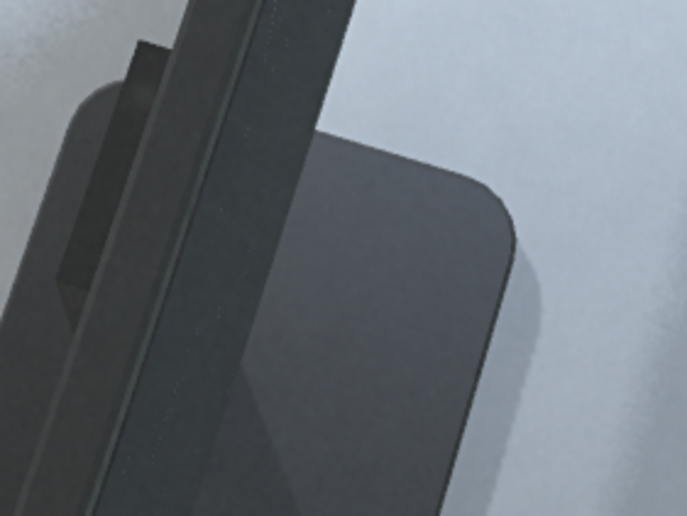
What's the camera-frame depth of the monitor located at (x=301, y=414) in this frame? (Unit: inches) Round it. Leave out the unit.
25
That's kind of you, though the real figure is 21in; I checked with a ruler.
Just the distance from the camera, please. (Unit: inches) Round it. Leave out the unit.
21
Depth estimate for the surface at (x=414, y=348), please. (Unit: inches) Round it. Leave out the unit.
21
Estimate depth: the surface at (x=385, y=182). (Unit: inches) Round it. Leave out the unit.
22
